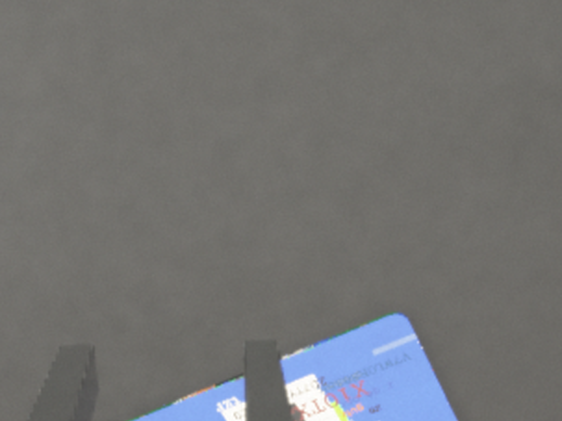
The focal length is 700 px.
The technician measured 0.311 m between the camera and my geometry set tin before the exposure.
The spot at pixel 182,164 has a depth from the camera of 0.13 m.
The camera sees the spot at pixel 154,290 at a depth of 0.142 m.
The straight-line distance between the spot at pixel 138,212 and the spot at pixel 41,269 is 0.023 m.
